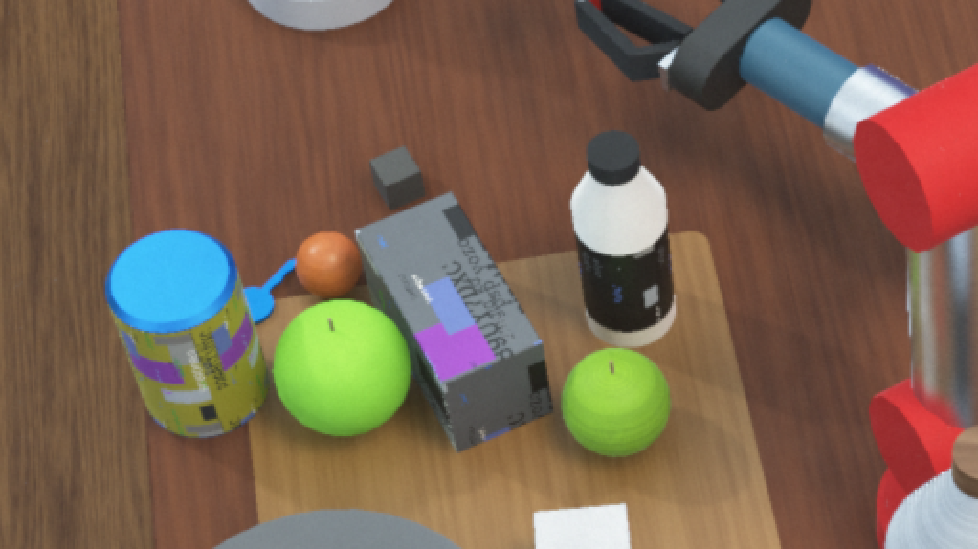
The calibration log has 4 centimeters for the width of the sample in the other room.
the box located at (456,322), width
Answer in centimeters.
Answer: 7
